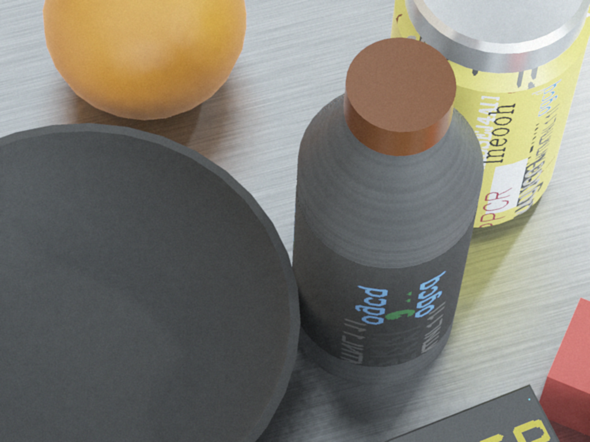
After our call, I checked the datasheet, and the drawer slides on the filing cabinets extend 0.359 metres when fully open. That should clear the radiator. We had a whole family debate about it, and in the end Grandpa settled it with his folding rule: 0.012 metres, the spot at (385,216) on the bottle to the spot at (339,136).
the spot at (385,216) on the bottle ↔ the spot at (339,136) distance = 0.012 metres
